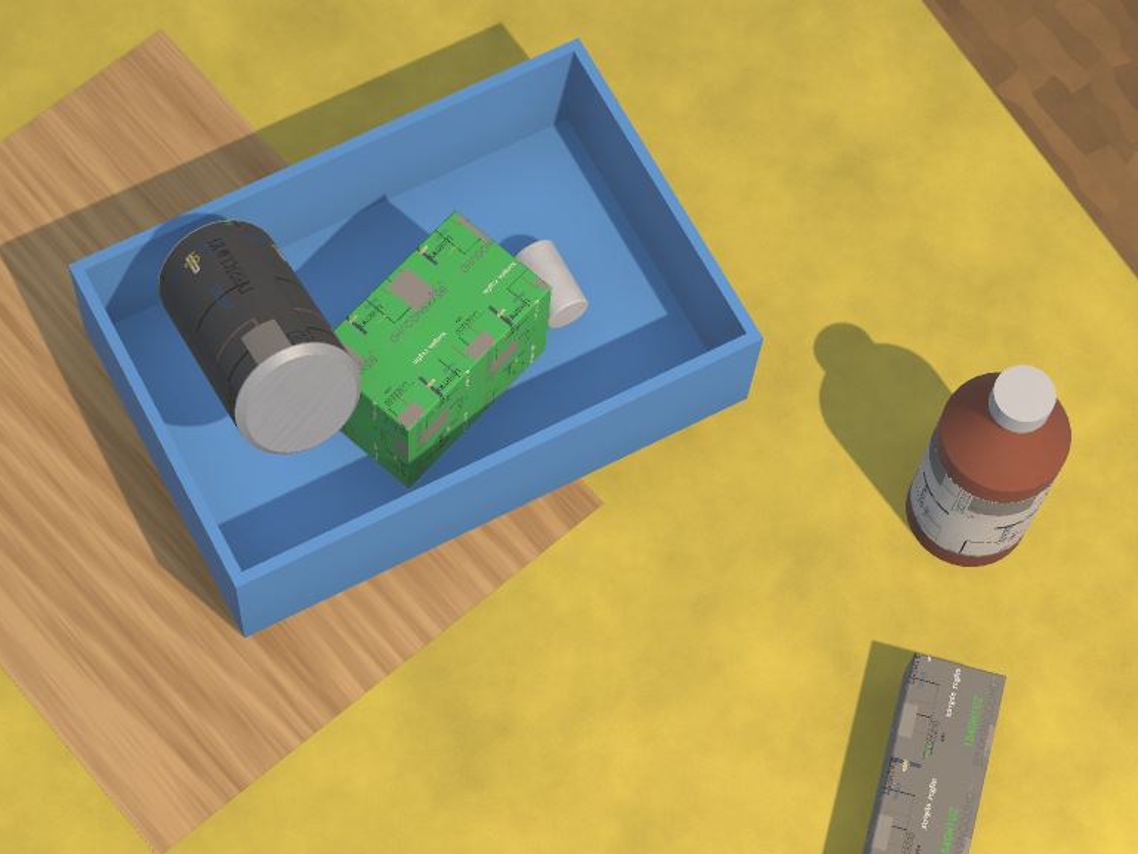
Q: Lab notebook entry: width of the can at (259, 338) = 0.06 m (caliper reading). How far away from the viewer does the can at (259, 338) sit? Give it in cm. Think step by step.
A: Physical size: about 6.0 cm (from the question)
Endpoints: (203, 369), (314, 302)
Apparent size = sqrt((314 - 203)^2 + (369 - 302)^2) = 130 px
Focal length: about 2770 px
Depth = focal length * physical size / apparent size = 2770 * 6.0 / 130 = 127.8 cm
